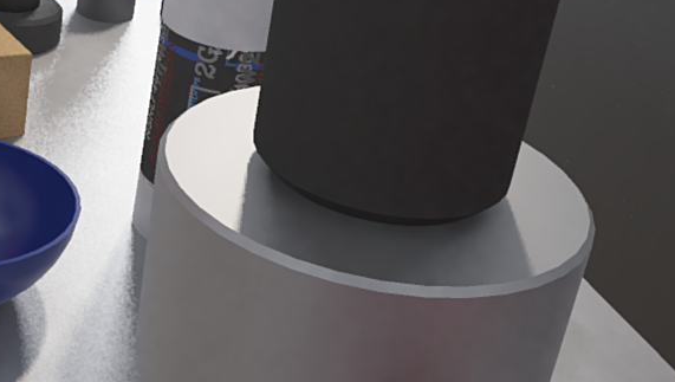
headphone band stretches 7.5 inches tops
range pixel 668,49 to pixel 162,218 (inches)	42.2
